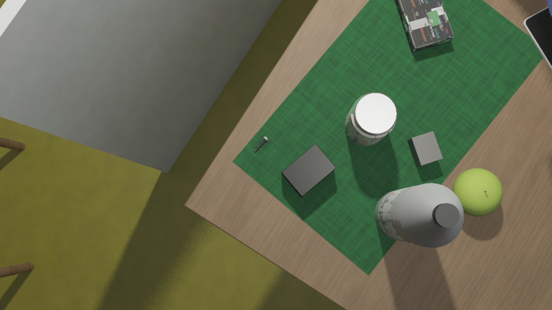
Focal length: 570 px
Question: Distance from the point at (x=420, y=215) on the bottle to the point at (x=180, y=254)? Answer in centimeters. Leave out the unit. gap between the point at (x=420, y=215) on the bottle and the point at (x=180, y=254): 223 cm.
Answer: 223

